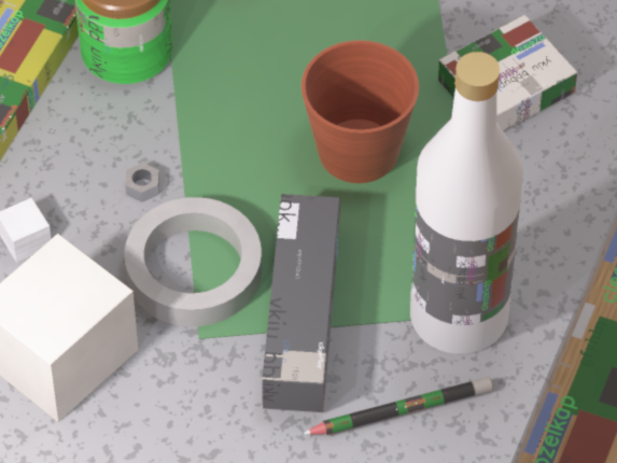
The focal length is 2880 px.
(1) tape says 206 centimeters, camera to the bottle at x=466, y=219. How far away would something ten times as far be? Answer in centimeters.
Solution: 2060
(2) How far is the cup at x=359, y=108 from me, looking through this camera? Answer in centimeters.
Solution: 232
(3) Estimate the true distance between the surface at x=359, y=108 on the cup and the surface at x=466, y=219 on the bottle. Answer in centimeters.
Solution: 29
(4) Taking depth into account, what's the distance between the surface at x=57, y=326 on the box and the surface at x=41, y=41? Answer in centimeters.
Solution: 32
